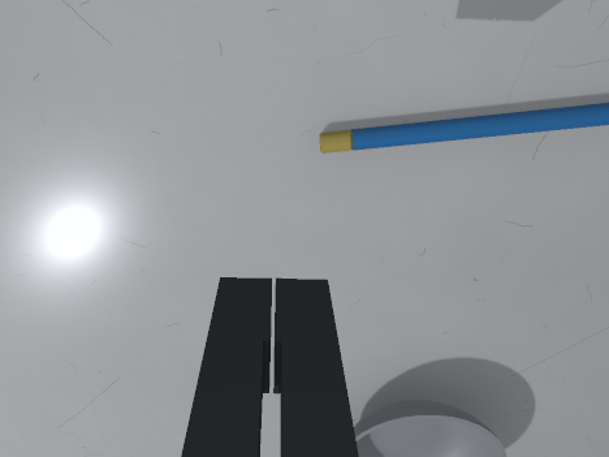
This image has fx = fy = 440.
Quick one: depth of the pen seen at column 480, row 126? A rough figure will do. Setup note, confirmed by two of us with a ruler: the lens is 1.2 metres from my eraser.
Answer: 0.21 metres
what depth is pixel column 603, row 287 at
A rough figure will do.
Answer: 0.26 metres
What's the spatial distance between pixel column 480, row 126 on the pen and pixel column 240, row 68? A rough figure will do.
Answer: 0.11 metres
